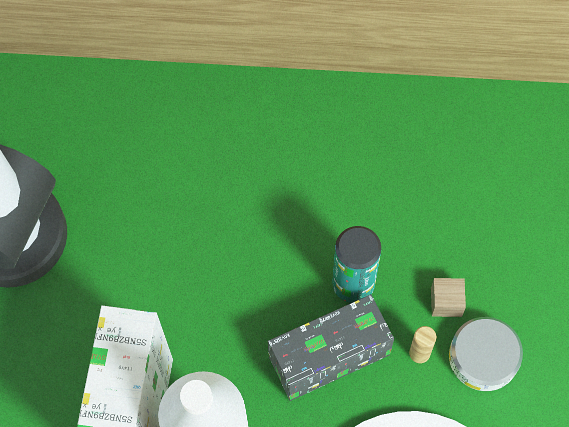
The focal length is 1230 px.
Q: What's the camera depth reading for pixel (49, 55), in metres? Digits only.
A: 1.66
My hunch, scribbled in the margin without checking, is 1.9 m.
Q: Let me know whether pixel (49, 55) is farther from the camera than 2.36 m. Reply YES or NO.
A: NO.
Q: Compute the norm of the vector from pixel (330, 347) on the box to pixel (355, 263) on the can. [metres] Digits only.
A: 0.11
